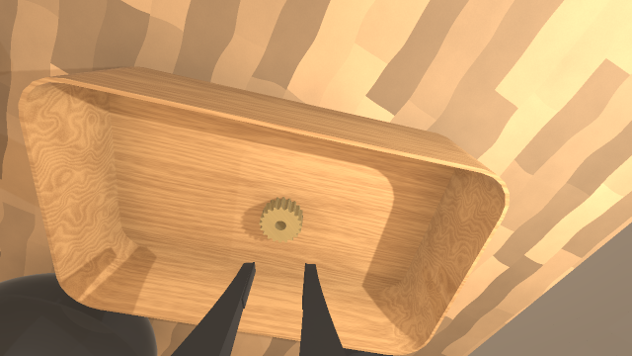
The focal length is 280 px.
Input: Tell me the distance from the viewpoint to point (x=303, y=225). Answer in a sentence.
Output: It's 27.4 cm away.
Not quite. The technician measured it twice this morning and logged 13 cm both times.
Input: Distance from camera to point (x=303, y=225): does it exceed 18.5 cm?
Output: no
